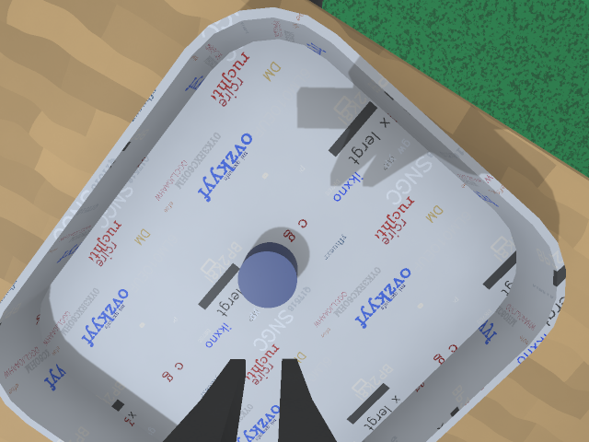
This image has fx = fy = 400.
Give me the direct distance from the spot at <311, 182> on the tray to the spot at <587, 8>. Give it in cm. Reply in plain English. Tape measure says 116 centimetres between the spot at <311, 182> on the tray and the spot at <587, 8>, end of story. It comes to 116 centimetres.
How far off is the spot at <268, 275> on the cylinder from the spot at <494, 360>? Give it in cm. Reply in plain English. 15.3 centimetres
